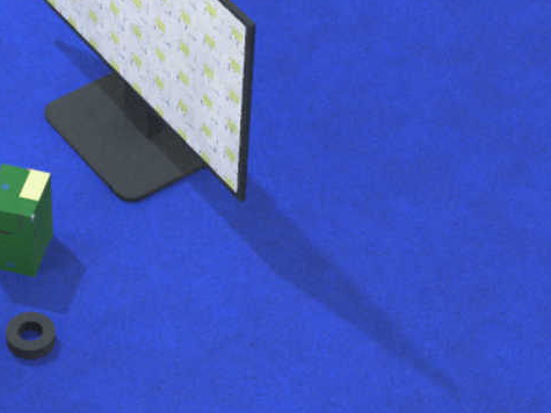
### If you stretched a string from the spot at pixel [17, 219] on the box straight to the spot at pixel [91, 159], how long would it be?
0.24m

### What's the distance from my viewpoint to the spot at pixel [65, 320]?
2.69m

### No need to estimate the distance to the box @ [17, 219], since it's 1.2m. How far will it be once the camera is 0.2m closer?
1m

